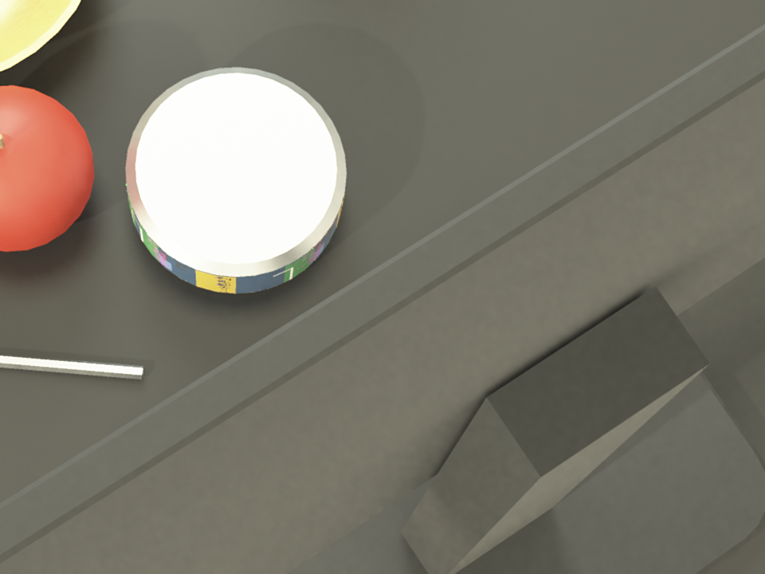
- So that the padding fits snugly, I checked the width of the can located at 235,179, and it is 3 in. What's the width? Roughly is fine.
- 3 in
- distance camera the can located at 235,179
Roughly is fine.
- approx. 28 in
